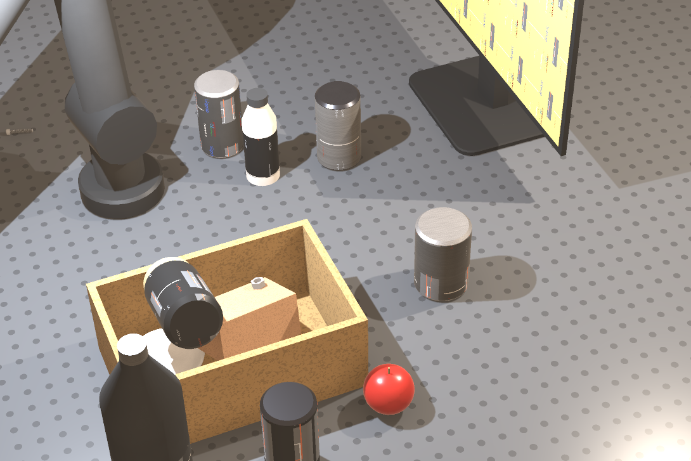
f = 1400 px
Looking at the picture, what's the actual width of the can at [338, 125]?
about 0.2 ft

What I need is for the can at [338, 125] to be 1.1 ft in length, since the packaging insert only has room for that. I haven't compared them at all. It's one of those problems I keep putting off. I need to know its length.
about 0.4 ft

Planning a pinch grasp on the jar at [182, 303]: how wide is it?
about 0.2 ft

